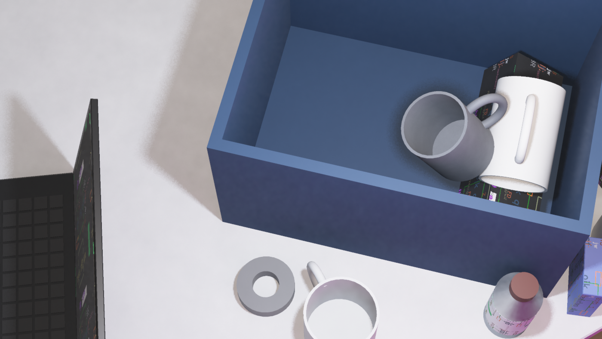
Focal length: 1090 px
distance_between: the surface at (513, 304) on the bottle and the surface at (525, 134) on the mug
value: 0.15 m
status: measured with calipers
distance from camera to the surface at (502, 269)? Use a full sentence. Measured from the camera, the surface at (502, 269) is 0.988 m away.
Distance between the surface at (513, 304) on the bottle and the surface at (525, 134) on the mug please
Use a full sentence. The direct distance between the surface at (513, 304) on the bottle and the surface at (525, 134) on the mug works out to 0.15 m.
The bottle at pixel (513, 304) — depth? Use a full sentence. Relative to the camera, the bottle at pixel (513, 304) sits at a depth of 0.943 m.
